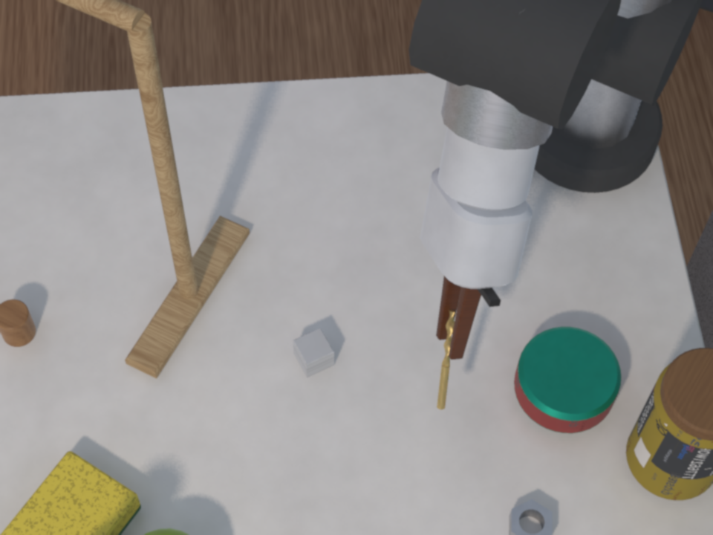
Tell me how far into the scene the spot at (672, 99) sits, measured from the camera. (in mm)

About 2109 mm.

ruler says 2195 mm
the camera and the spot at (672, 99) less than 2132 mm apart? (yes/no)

No.

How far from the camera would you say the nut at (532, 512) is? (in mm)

About 1125 mm.

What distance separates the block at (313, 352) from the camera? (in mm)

About 1176 mm.

